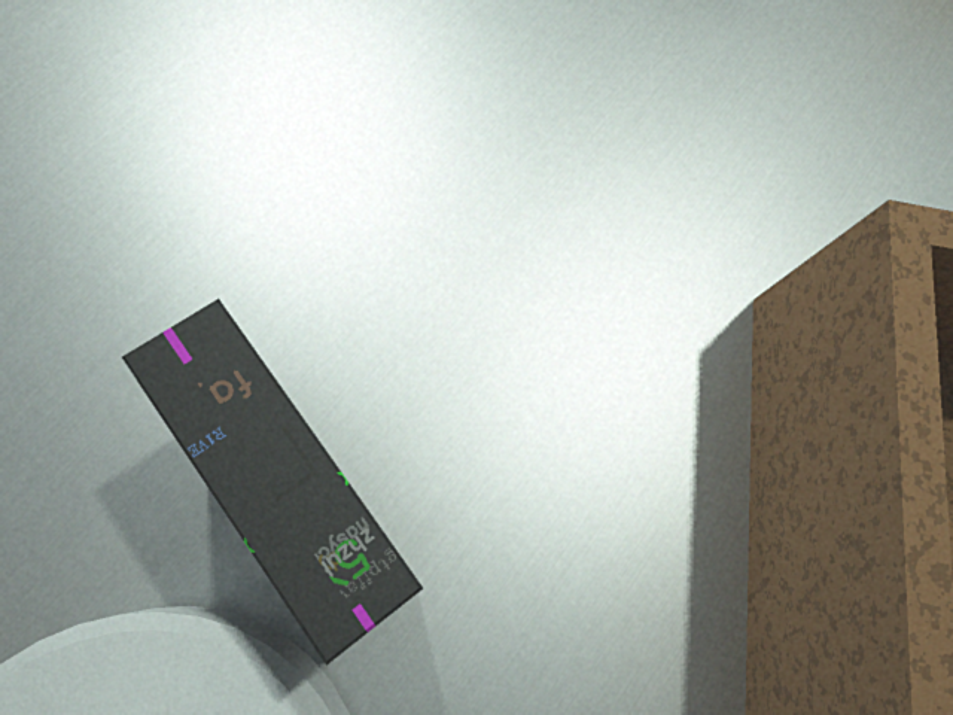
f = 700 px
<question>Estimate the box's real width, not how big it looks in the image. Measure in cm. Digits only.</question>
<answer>2.5</answer>
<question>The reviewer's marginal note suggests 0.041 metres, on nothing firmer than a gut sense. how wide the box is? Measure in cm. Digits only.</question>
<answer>2.5</answer>
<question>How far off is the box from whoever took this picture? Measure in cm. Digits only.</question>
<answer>15.2</answer>
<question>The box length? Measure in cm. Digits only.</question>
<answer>8.1</answer>
